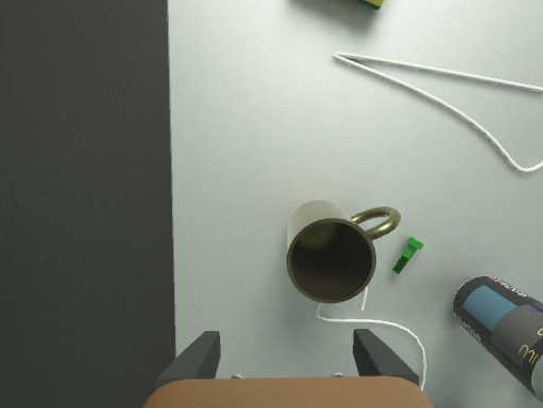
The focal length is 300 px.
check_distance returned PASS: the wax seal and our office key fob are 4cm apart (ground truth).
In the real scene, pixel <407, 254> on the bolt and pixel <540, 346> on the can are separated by 13cm, point to point.
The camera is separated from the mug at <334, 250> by 32cm.
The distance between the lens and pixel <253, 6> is 29cm.
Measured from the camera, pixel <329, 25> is 29cm away.
